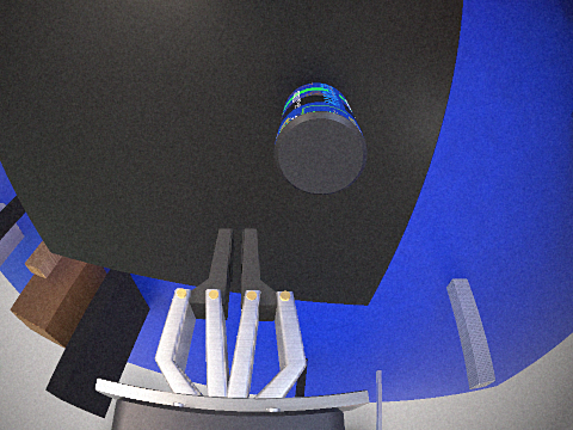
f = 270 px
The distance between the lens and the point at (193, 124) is 31 cm.
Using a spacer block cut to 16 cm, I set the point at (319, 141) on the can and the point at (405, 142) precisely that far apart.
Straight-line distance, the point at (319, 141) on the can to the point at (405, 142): 16 cm.
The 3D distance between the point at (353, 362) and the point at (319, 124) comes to 271 cm.
